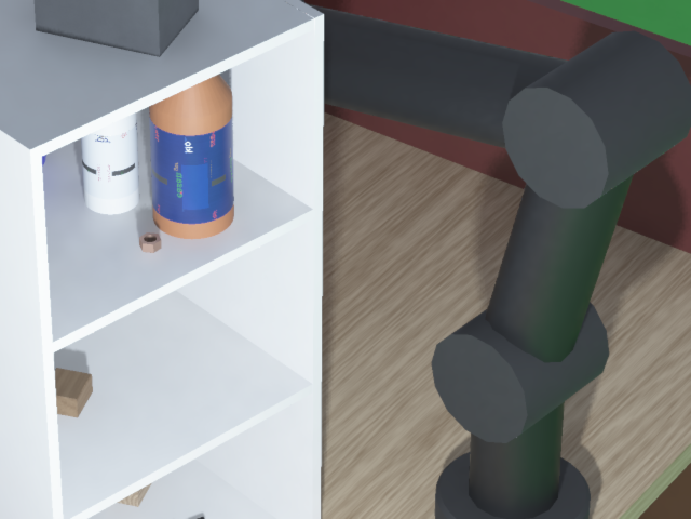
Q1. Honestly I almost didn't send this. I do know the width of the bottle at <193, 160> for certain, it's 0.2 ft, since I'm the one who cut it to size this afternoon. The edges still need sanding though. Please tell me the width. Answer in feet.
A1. 0.2 ft

